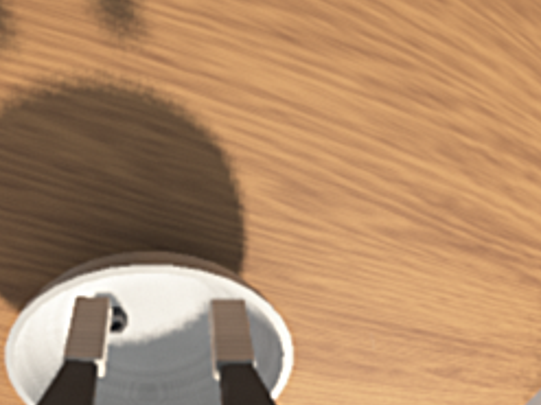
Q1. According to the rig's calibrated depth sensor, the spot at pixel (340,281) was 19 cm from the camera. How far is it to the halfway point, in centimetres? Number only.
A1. 9.5

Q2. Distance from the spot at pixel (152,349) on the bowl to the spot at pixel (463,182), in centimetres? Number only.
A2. 13

